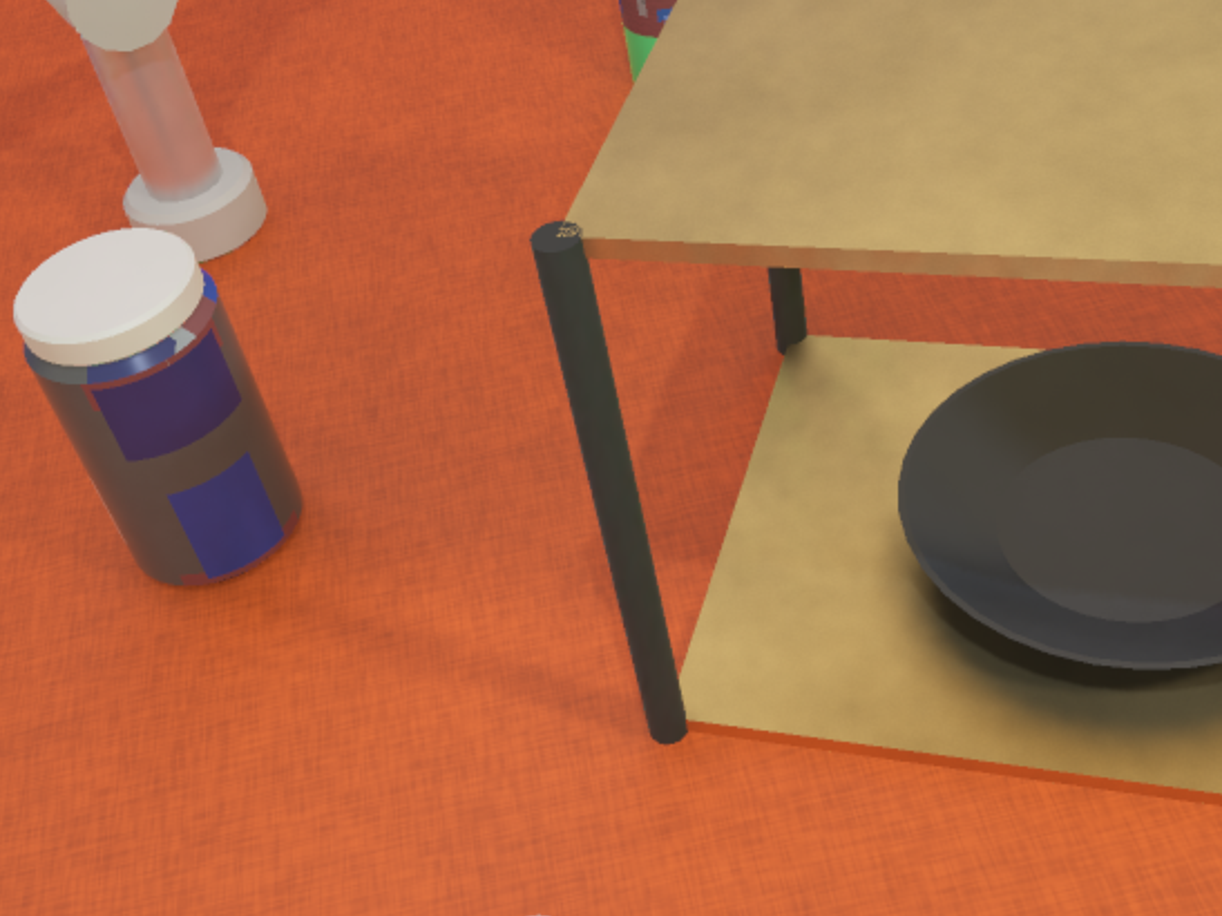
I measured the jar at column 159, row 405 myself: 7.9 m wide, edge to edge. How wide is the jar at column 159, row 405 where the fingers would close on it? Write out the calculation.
7.9 m can't be right, so I'll go by the picture.
Depth ≈ 67.2 cm
Edges: (74, 450), (245, 364)
Size in the image = sqrt((245 - 74)^2 + (450 - 364)^2) = 191 px
Focal length ≈ 1600 px
True size = depth * size in the image / focal length = 67.2 * 191 / 1600 = 8.0 cm
